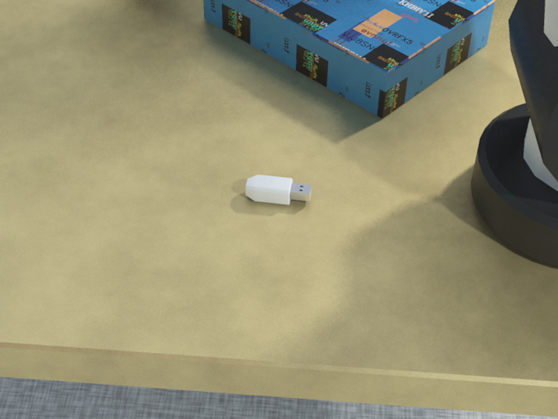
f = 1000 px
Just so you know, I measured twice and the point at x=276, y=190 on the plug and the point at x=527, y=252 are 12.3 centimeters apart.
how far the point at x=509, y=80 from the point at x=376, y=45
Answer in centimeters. 8.7 centimeters
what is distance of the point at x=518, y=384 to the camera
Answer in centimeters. 42 centimeters
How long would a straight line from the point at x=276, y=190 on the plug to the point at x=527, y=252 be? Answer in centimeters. 12.3 centimeters
